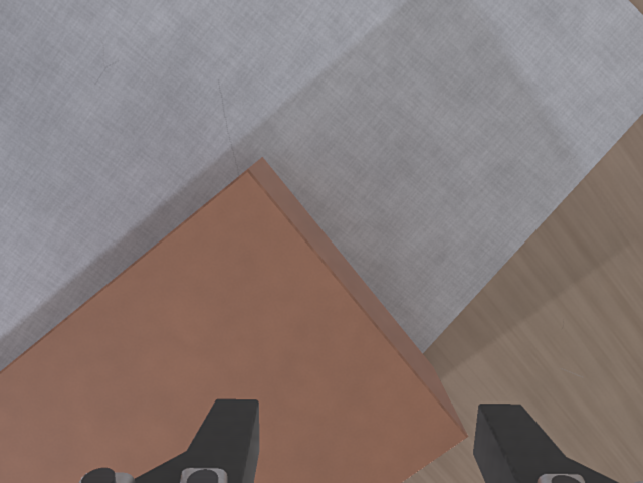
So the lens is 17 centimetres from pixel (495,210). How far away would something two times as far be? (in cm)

34

